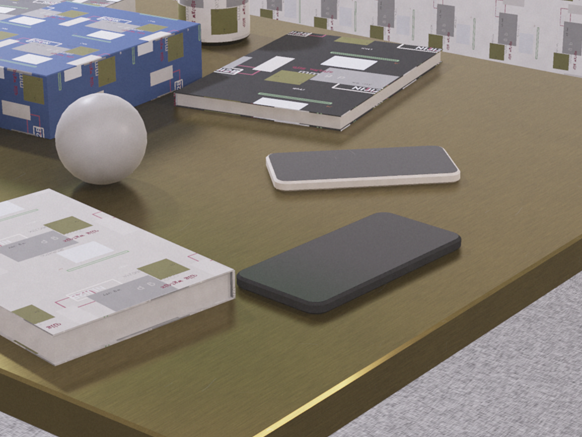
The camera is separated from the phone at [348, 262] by 1027 millimeters.
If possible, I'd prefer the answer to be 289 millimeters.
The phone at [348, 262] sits 1027 millimeters from the camera.
